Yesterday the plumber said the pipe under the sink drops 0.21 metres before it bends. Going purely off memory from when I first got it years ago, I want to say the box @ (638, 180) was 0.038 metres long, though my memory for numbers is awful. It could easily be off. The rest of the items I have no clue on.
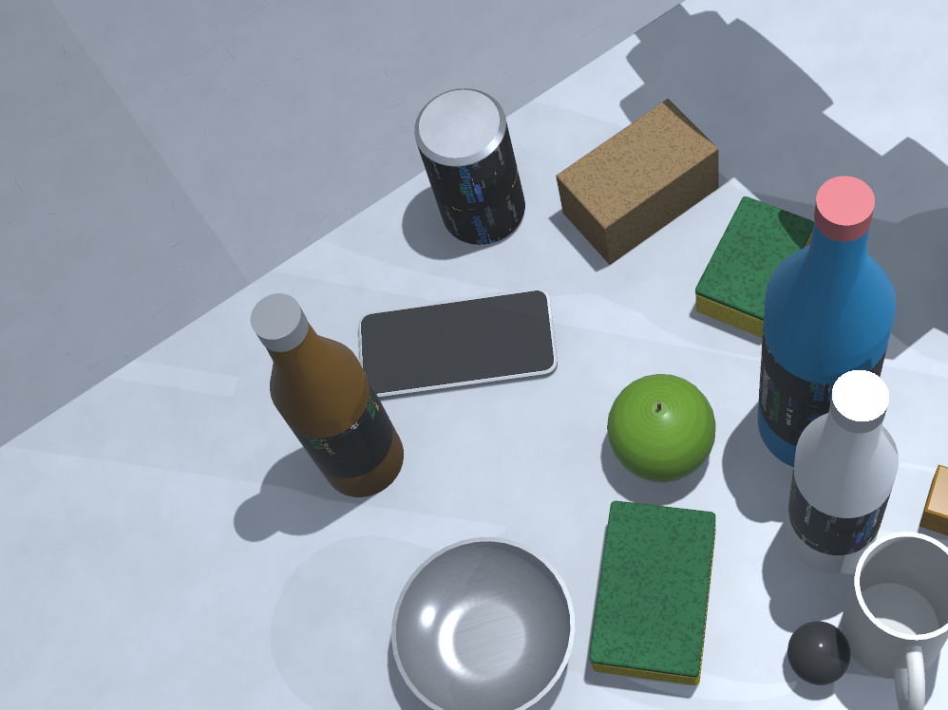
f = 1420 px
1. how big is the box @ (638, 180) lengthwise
0.118 metres
